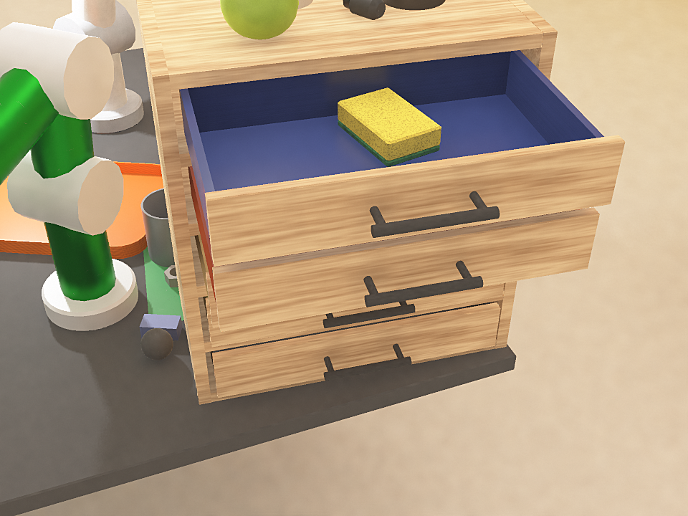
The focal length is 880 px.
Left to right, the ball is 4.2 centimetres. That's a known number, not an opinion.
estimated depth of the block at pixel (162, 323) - 121.4 centimetres
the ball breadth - 4.2 centimetres
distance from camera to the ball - 116.1 centimetres
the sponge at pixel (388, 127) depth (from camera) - 88.2 centimetres
